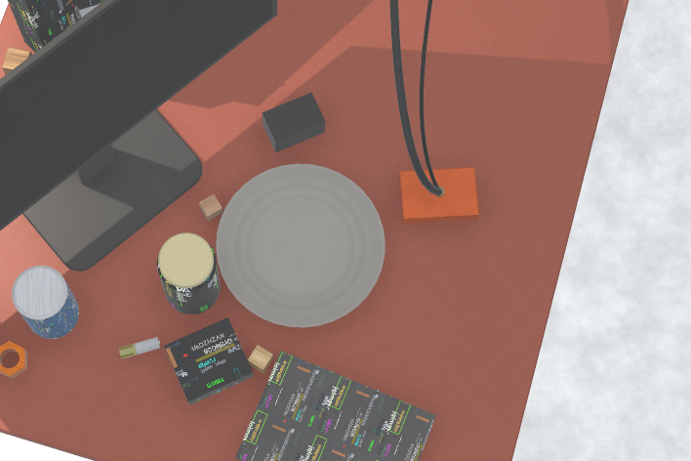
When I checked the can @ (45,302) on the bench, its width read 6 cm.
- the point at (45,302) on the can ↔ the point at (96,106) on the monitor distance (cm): 23
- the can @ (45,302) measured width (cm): 6
